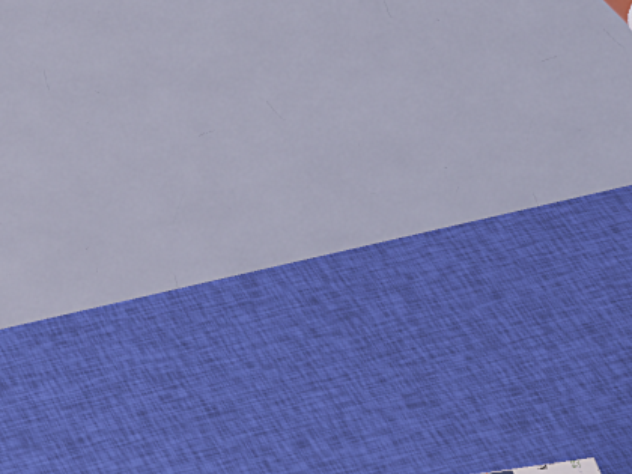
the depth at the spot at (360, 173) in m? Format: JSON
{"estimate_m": 3.53}
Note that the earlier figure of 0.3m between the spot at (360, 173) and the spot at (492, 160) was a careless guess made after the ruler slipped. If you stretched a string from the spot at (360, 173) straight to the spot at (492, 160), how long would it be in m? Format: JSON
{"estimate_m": 0.11}
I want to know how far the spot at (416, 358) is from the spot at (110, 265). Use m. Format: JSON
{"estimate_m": 1.5}
